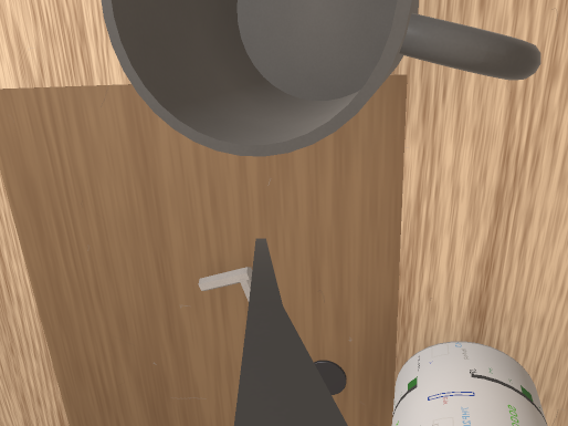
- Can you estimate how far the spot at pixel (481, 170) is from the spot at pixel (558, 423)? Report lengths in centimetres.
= 13.3
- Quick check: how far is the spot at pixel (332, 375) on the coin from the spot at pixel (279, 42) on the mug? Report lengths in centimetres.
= 17
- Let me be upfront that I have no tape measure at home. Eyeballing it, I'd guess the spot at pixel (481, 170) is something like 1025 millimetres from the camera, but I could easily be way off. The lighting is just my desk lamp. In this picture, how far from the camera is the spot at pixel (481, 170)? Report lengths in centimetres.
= 20
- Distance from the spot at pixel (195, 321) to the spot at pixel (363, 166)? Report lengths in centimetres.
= 13.2
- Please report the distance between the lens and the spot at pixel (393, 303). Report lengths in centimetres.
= 23.1
